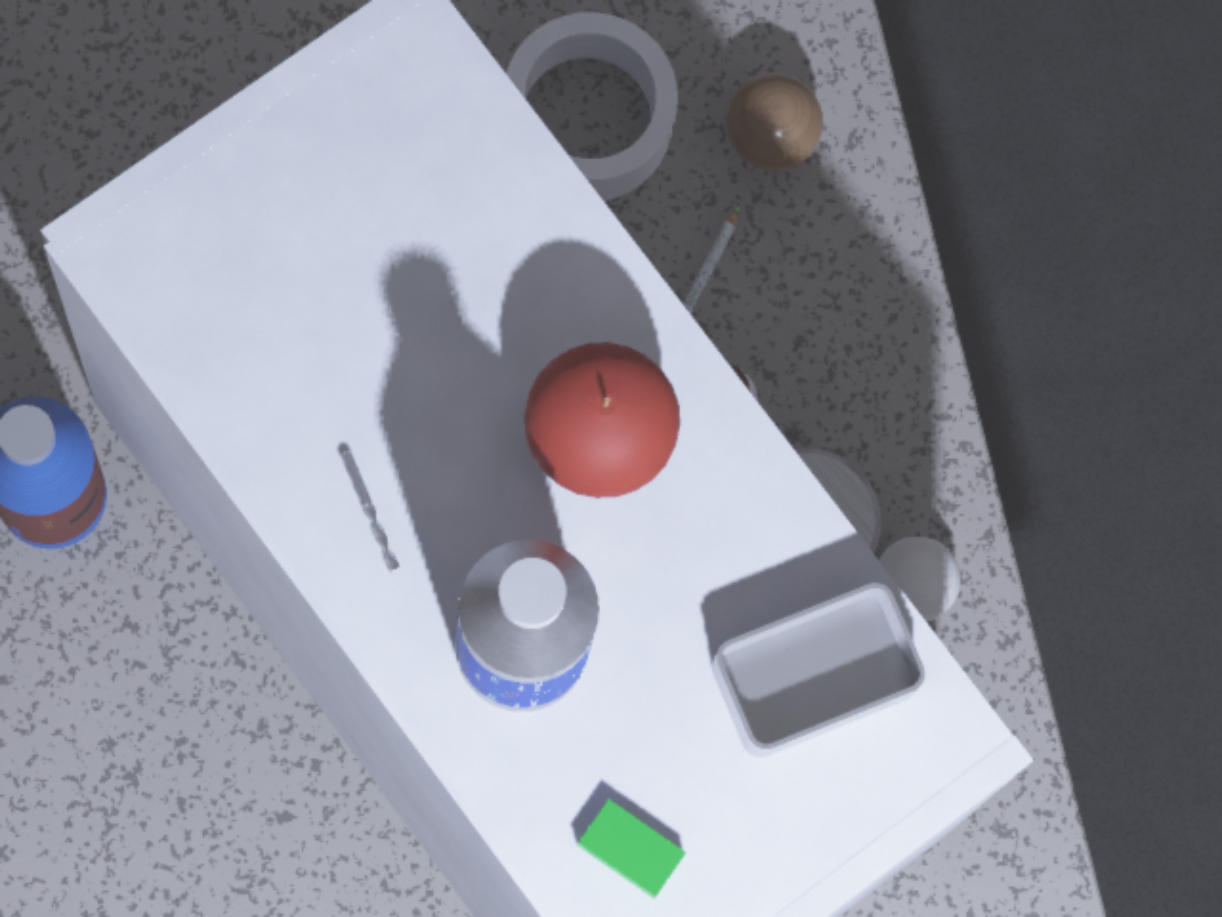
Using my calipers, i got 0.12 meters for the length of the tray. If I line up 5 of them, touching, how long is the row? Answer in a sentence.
Going by the figure you gave, it's 0.6 meters.
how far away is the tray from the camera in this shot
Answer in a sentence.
The camera sees the tray at a depth of 2.44 meters.
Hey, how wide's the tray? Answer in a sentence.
In reality, the tray is 0.07 meters wide.
